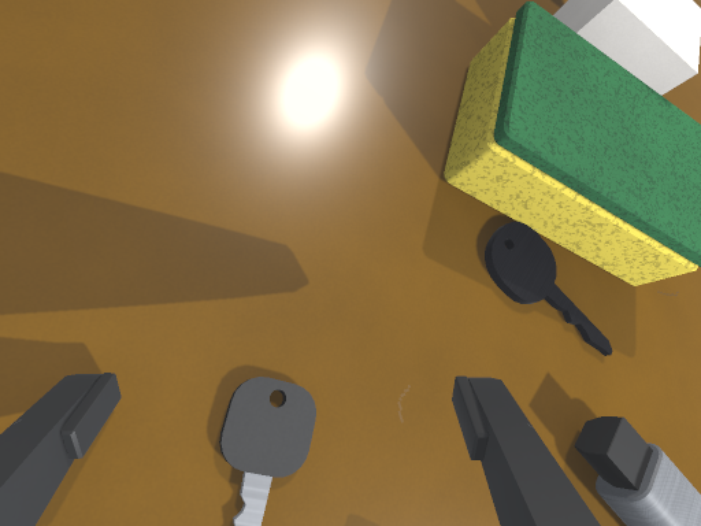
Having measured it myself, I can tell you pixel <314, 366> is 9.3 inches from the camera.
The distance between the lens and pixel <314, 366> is 9.3 inches.
